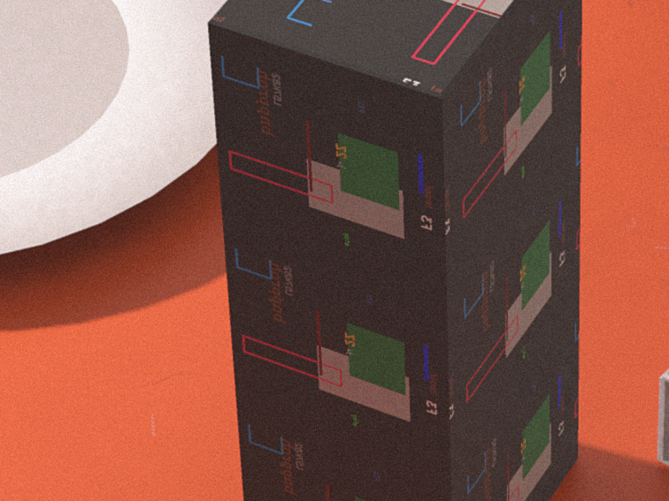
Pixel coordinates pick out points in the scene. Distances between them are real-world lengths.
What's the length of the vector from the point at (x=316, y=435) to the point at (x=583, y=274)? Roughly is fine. 0.16m
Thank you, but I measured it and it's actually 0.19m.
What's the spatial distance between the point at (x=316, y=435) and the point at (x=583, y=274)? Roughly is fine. 0.19m
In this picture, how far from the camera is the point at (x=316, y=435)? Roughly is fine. 1.25m
